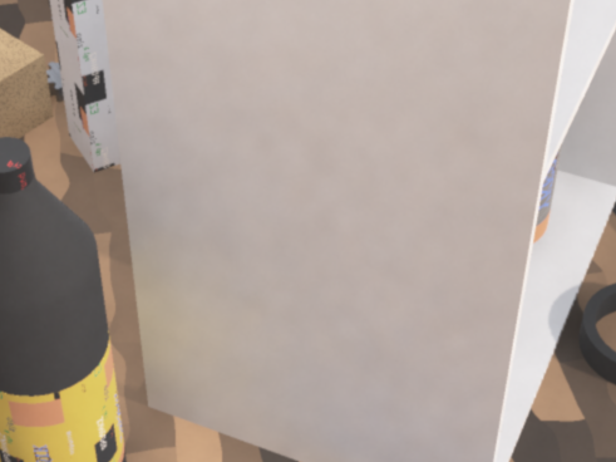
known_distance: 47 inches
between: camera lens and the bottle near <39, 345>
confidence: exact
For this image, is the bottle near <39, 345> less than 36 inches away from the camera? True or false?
false
